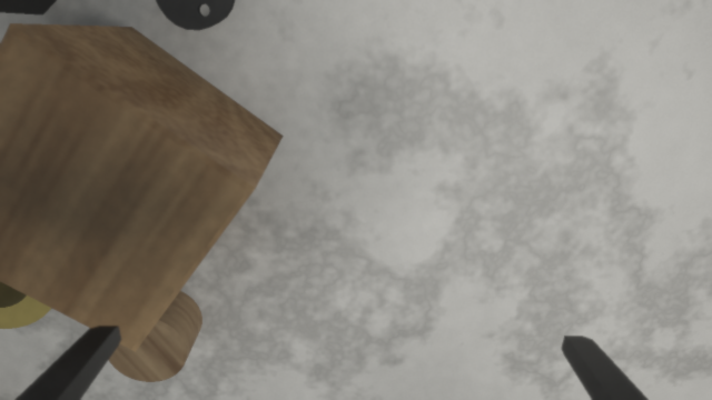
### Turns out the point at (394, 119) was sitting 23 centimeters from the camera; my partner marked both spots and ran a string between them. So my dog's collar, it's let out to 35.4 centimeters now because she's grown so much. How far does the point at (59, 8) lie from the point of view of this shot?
It's 20.5 centimeters away.

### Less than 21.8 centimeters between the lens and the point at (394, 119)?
no

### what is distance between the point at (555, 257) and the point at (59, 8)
It comes to 29.3 centimeters.

